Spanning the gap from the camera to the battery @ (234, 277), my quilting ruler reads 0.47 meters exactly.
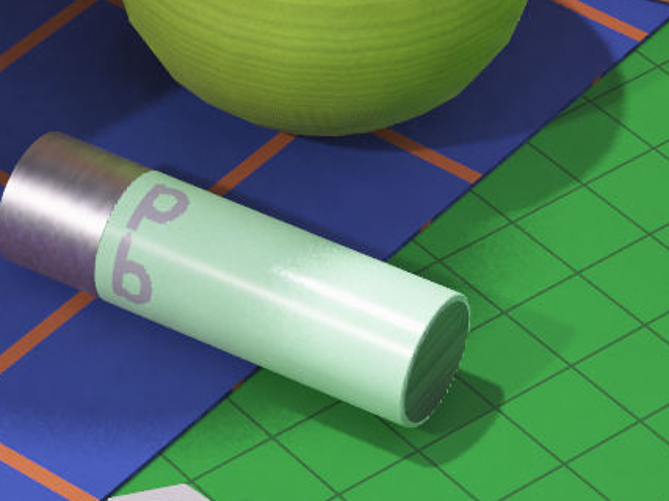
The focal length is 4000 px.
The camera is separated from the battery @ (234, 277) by 0.47 meters.
